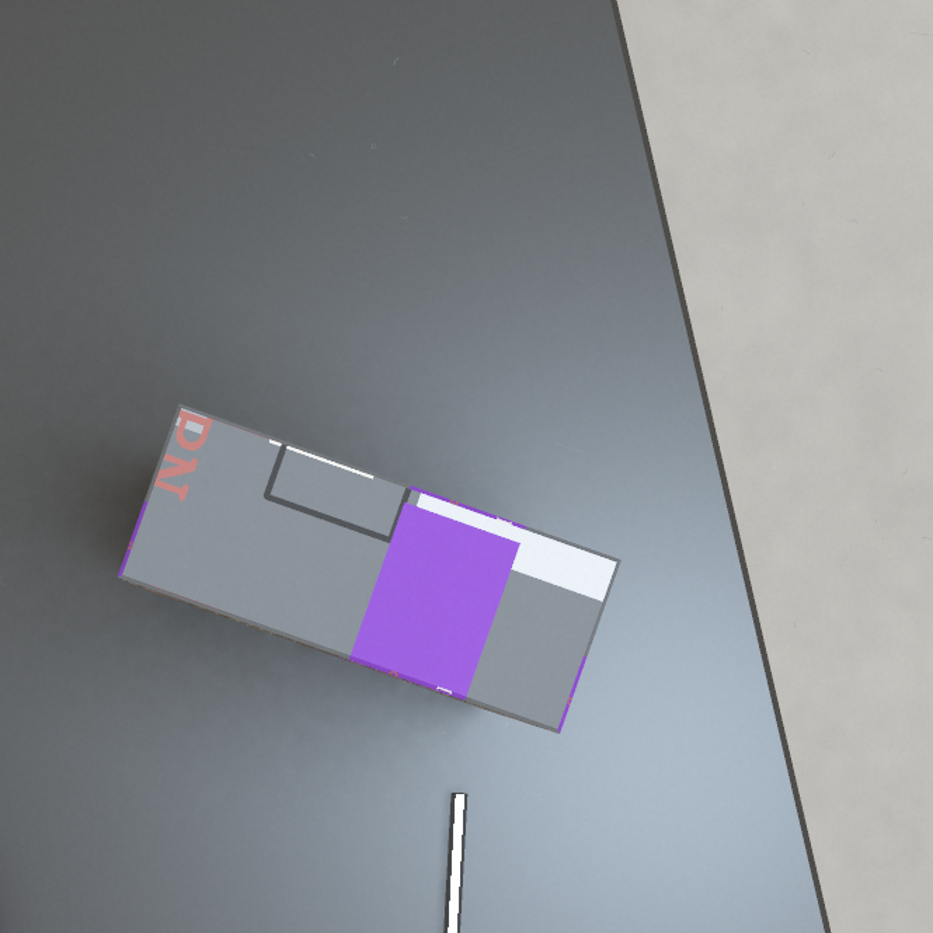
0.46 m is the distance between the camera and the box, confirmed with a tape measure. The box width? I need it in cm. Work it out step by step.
Depth = 46.0 cm (given)
Endpoints: (337, 657), (400, 481)
Size in pixels = √((400 - 337)² + (657 - 481)²) = 187 px
Focal length ≈ 2600 px
Real size = depth · size in pixels / focal length = 46.0 · 187 / 2600 = 3.3 cm
